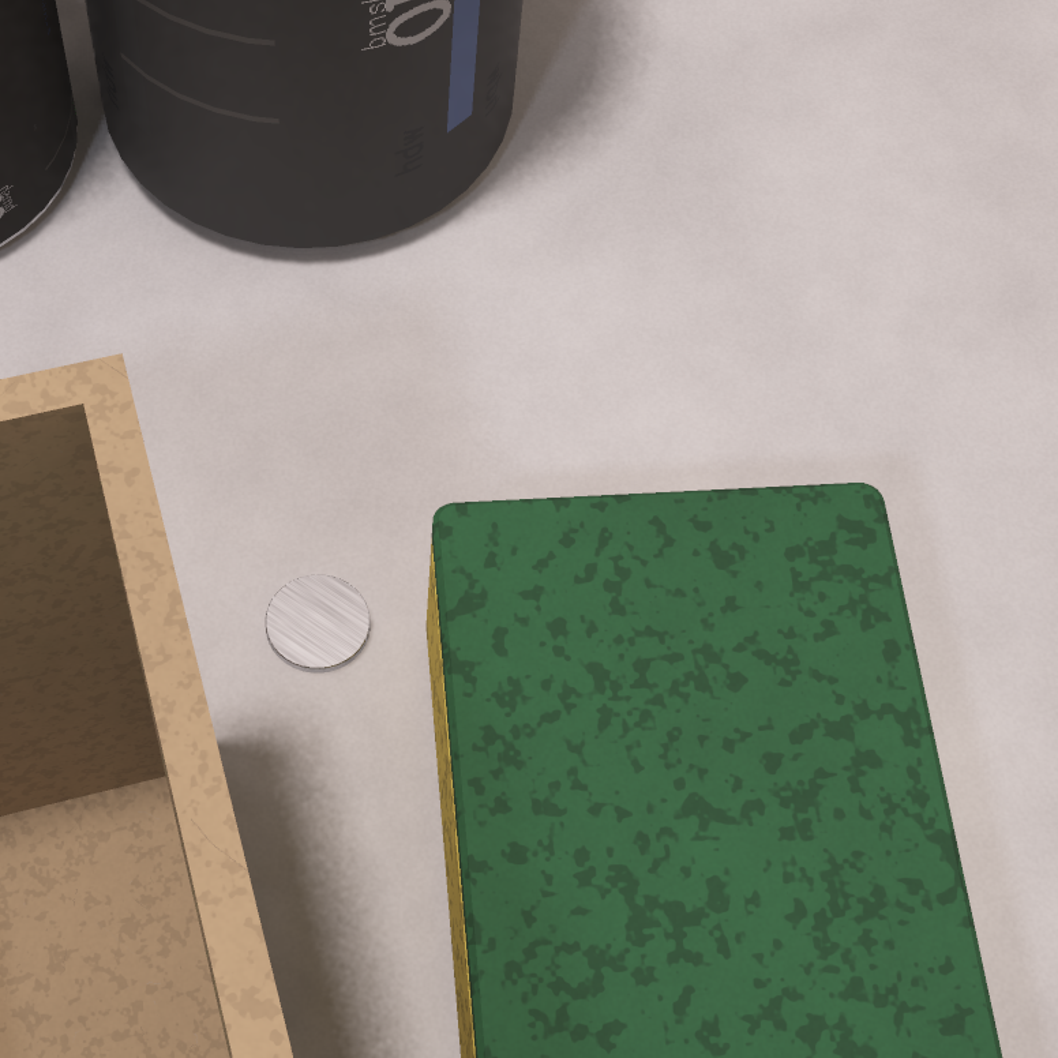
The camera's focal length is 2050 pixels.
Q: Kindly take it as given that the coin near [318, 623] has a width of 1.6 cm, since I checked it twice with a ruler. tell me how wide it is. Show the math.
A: Physical span = 1.6 cm (from the question)
No estimate is needed, so the answer is 1.6 cm.
